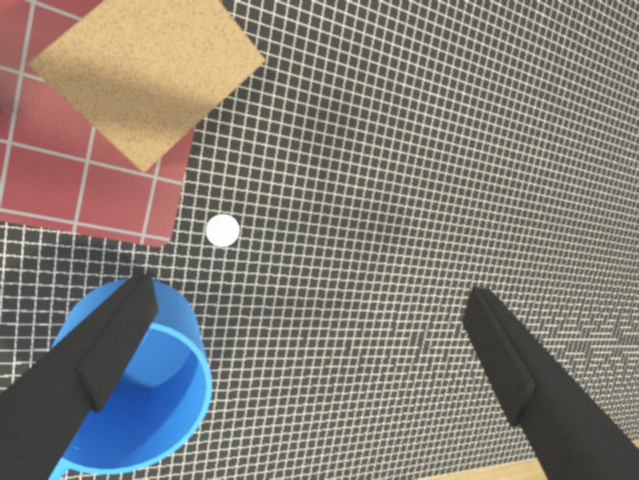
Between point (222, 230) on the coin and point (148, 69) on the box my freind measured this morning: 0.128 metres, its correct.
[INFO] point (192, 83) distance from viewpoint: 0.201 metres
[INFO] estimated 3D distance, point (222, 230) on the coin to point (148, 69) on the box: 0.128 metres
